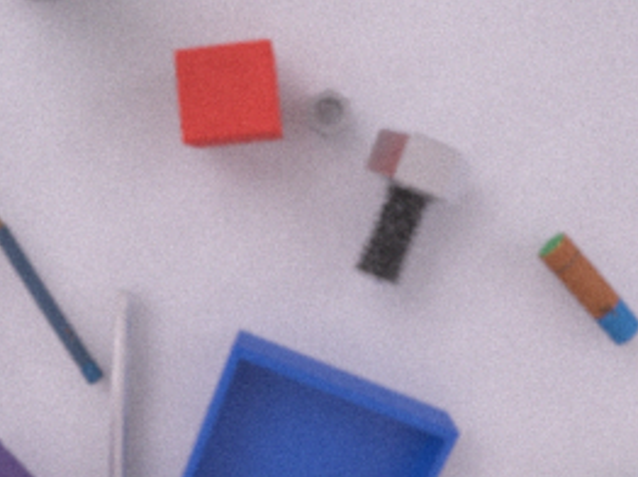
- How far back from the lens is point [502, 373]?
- ~268 mm
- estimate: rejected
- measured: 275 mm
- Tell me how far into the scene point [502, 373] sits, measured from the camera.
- 275 mm
